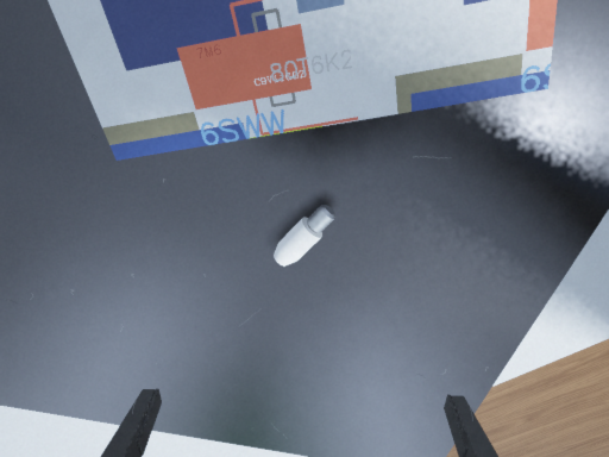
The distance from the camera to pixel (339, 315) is 26.6 cm.
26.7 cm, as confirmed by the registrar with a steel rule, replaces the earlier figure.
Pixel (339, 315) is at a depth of 26.7 cm.
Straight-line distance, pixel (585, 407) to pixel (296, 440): 122.4 cm.
